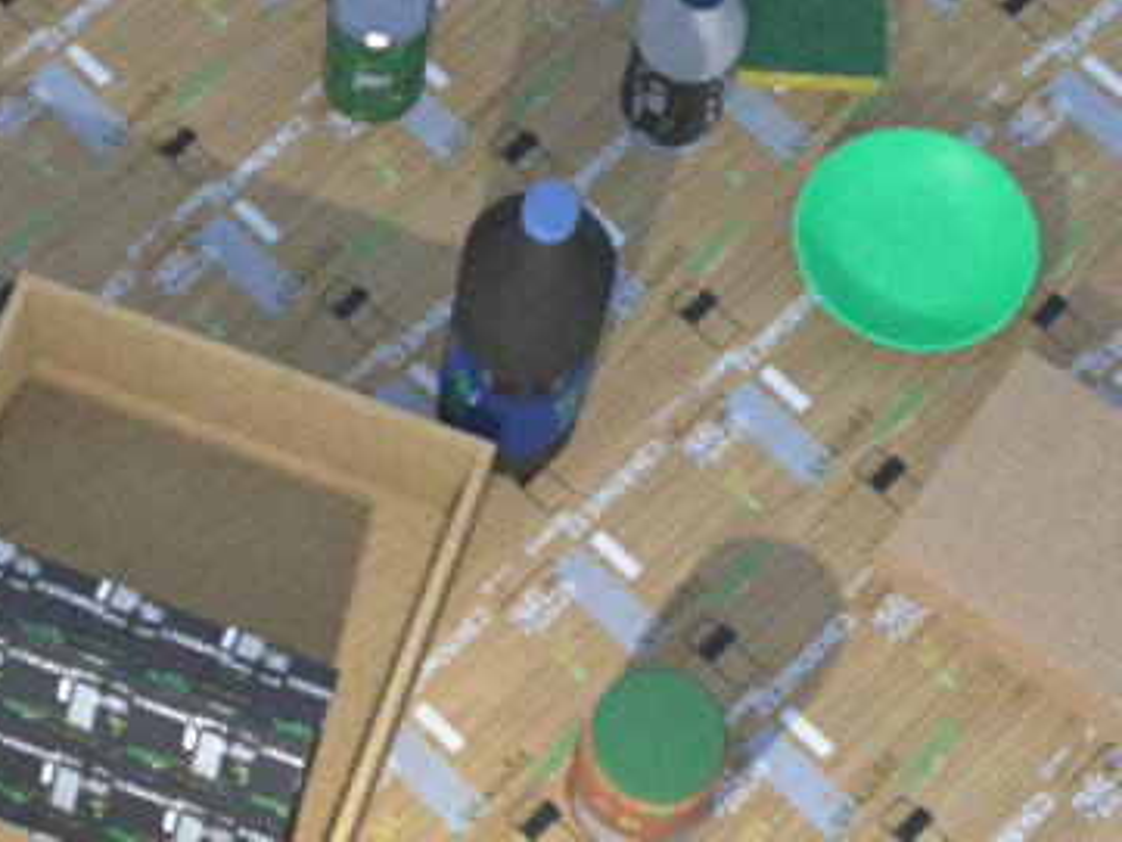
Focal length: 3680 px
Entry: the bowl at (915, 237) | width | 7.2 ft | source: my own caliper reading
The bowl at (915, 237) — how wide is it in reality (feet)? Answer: About 0.5 ft, going by the photo. Is 7.2 ft a typo?
